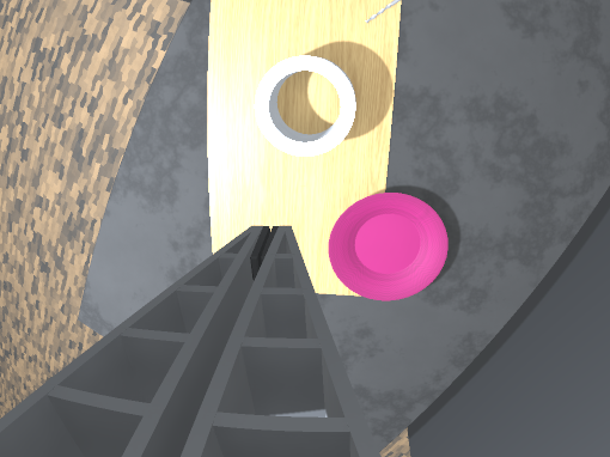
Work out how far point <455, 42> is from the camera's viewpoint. Close to 41.3cm.
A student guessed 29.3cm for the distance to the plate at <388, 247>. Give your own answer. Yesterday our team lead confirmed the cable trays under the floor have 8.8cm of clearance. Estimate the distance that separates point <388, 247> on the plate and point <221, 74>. Just about 29.5cm.
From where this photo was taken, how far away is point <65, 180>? Approximately 147.6cm.
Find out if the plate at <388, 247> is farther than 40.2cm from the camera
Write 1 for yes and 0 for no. 1
